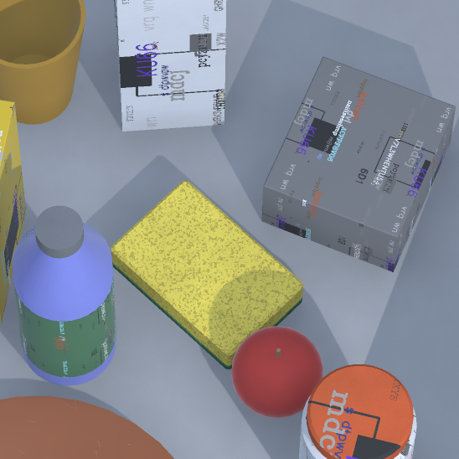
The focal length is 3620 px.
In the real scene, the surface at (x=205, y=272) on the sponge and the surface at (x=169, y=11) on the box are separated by 0.19 m, point to point.
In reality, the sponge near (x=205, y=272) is 0.08 m wide.
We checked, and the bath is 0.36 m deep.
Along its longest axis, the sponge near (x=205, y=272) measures 0.11 m.
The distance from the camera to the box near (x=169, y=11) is 2.31 m.
